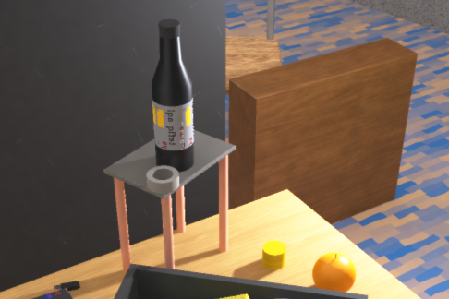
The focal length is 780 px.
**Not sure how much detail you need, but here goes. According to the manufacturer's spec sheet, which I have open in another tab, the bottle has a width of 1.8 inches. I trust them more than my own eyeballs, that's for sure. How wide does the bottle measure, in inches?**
1.8 inches

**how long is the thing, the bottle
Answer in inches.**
7.2 inches

